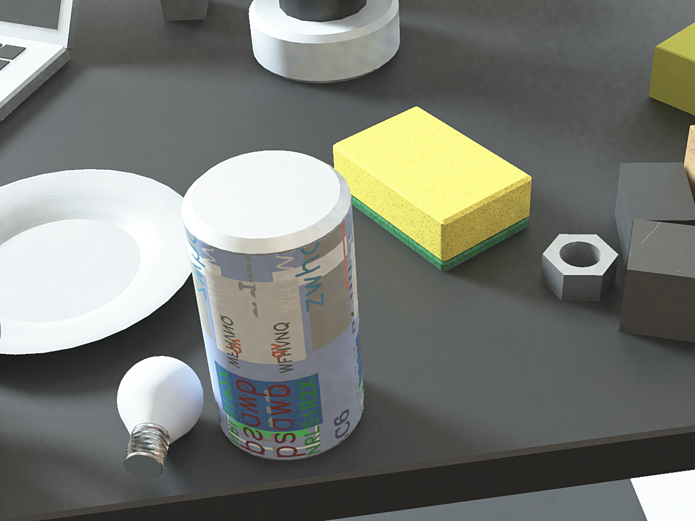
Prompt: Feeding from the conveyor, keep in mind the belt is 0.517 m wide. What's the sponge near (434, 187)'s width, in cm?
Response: 6.8 centimeters

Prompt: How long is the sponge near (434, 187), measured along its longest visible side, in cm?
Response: 10 centimeters

